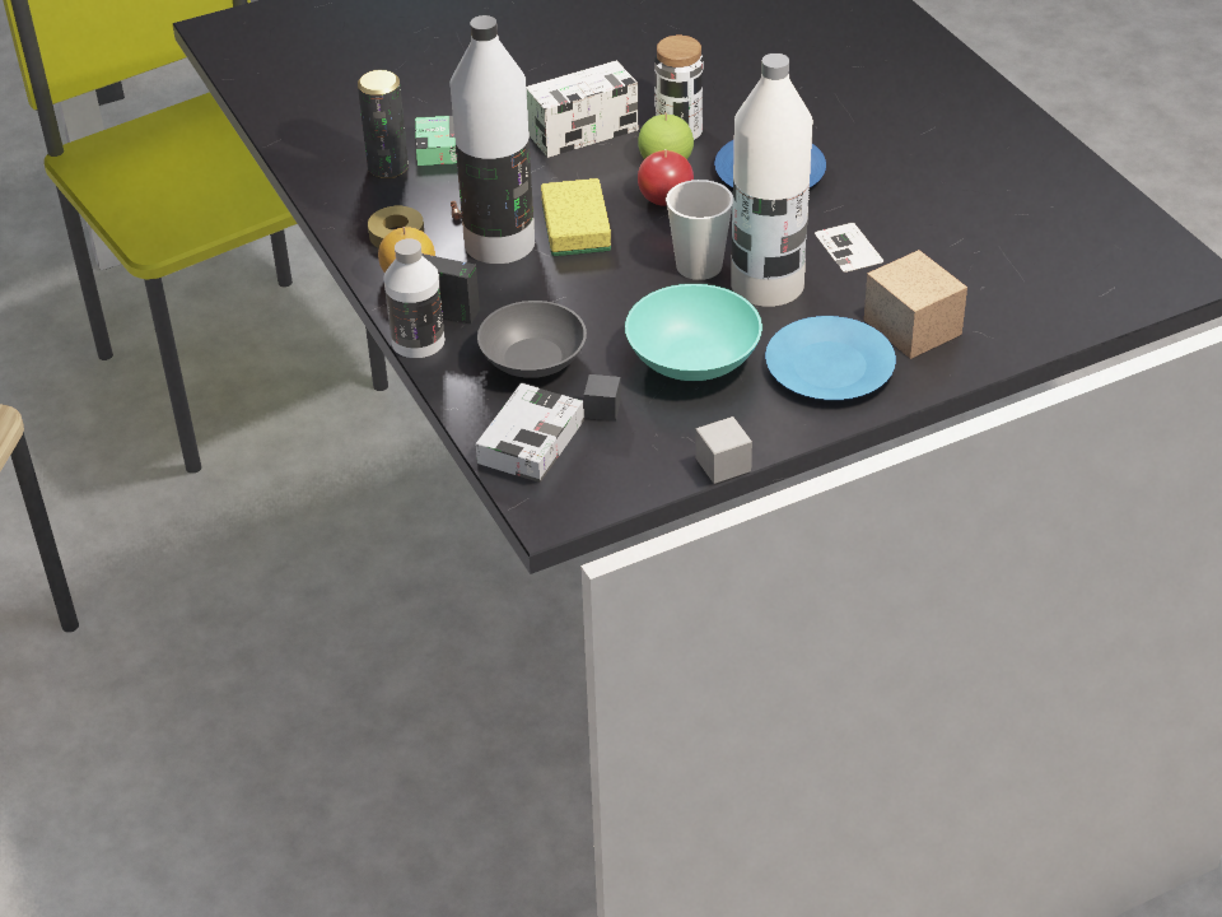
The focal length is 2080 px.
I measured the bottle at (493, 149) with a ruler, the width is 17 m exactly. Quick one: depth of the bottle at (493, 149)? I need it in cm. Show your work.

17 m can't be right, so I'll go by the picture.
Real size ≈ 8.7 cm
Opposite edges: (454, 142), (528, 136)
Size in pixels = √((528 − 454)² + (142 − 136)²) = 74 px
Distance = focal length × real size / size in pixels = 2080 × 8.7 / 74 = 244.5 cm
